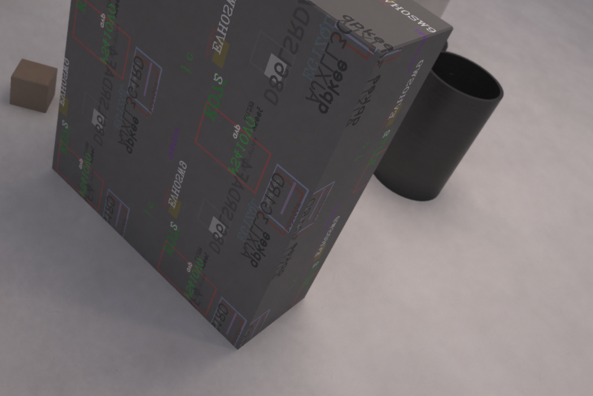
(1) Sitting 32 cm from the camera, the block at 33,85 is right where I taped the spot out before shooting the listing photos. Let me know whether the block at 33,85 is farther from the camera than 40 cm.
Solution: no
